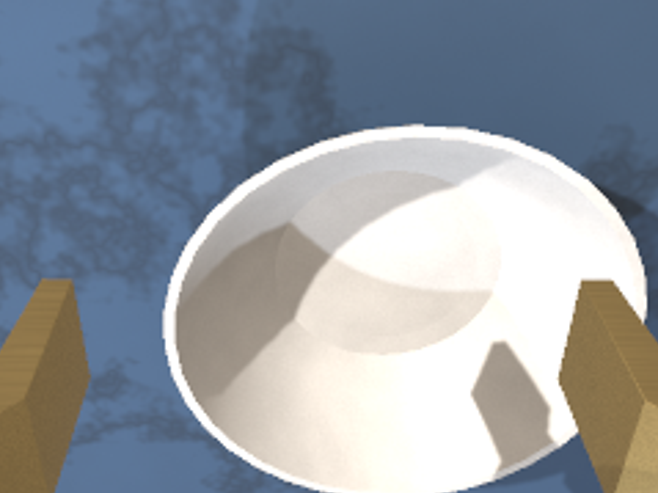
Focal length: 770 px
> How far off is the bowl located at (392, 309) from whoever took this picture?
Roughly 0.259 m.
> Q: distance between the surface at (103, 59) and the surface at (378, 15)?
Roughly 0.077 m.
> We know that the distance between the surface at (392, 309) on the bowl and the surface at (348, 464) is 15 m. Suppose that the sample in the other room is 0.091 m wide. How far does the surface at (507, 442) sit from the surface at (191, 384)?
Roughly 0.103 m.
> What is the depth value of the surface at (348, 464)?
Roughly 0.26 m.
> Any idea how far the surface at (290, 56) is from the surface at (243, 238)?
Roughly 0.055 m.
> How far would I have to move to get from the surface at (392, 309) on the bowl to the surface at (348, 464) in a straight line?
It looks closer to 0.052 m, so I'd double-check that 15 m.
